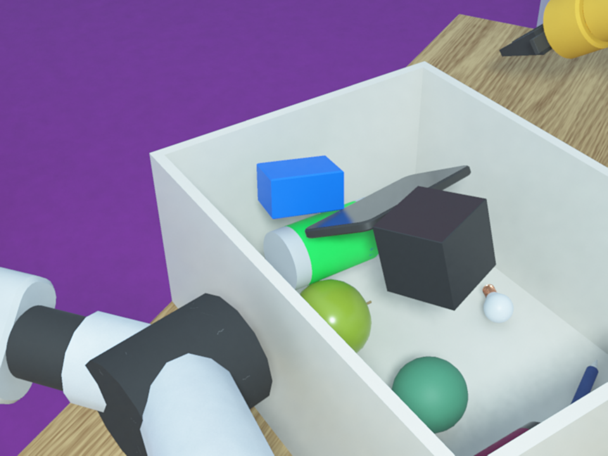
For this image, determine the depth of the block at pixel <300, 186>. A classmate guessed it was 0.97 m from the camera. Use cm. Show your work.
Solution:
Actual span ≈ 7.6 cm
Edges: (257, 192), (343, 181)
Span in the image = √((343 − 257)² + (192 − 181)²) = 87 px
Focal length ≈ 840 px
Distance = focal length × actual span / span in the image = 840 × 7.6 / 87 = 73.4 cm
